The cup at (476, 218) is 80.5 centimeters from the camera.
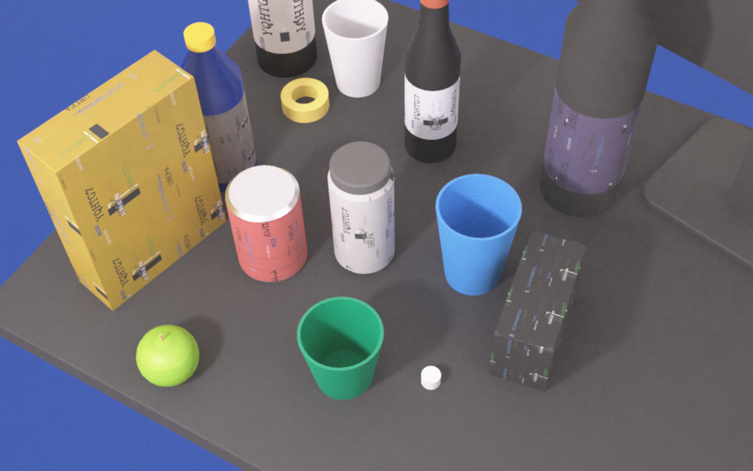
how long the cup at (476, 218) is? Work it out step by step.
Distance = 80.5 cm (from the question)
Endpoints: (452, 286), (489, 175)
Span in pixels = √((489 − 452)² + (286 − 175)²) = 117 px
Focal length ≈ 1010 px
True span = distance × span in pixels ÷ focal length = 80.5 × 117 ÷ 1010 = 9.3 cm
